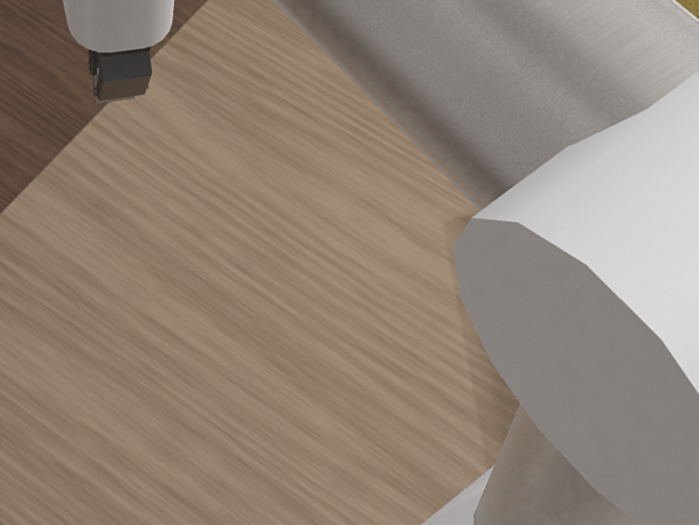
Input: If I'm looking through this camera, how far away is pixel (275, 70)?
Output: Its depth is about 101.4 cm.
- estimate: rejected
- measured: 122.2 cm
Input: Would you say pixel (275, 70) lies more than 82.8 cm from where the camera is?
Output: yes
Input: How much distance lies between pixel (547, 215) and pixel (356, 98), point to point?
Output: 84.6 cm
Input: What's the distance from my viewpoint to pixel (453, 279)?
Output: 112.5 cm.
